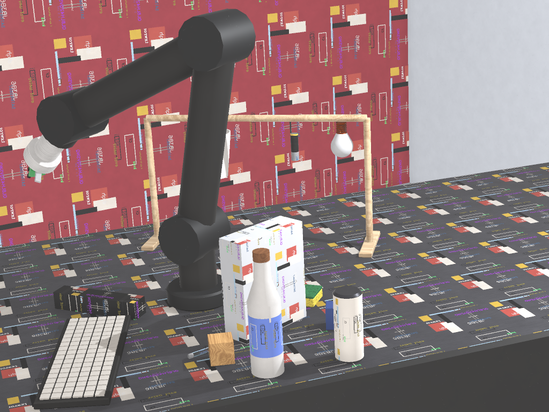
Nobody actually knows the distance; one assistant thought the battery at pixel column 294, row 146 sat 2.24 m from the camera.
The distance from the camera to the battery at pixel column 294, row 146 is 2.41 m.
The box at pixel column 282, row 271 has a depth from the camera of 2.01 m.
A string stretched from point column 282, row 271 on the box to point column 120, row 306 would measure 0.36 m.
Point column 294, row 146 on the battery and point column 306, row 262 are 0.27 m apart.
